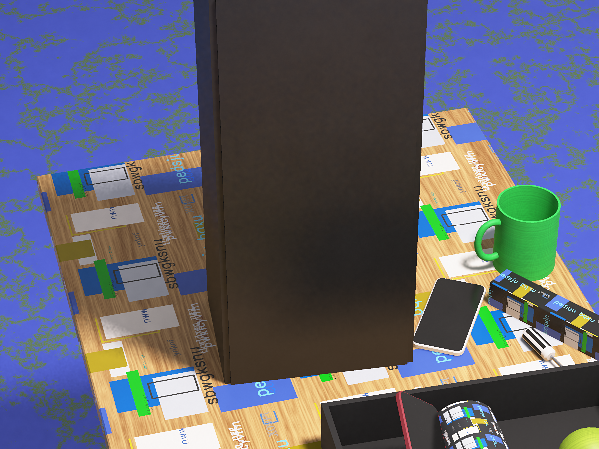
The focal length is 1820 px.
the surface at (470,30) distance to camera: 4.8 m.
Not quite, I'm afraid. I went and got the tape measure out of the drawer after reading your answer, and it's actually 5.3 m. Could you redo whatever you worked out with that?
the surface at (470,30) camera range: 5.3 m.
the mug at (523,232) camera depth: 2.8 m.
